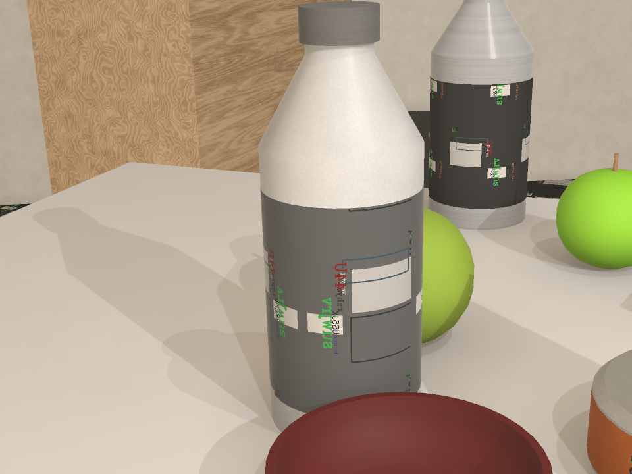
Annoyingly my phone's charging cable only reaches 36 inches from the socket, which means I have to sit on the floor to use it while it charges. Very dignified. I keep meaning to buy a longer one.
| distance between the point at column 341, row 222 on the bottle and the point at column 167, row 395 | 5.2 inches |
